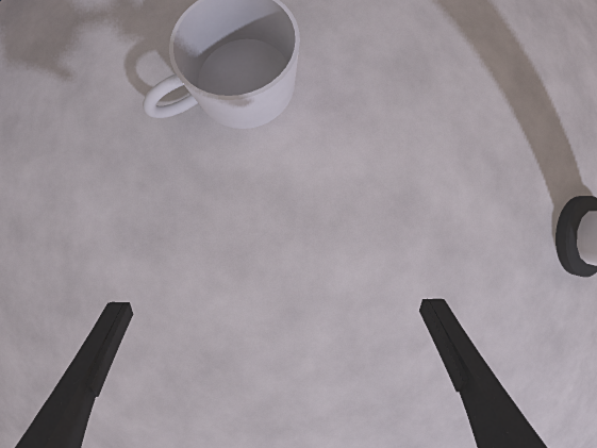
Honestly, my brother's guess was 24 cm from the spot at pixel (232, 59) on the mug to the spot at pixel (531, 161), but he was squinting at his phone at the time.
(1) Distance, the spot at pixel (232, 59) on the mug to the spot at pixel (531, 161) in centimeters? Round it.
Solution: 31 cm
